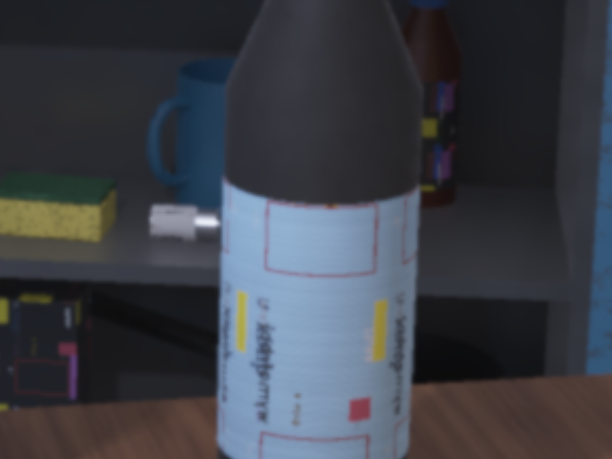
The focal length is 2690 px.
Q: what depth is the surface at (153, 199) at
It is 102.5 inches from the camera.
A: Depth: 102.5 inches.
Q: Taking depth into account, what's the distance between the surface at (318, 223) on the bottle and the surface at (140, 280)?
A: I get 47.1 inches.
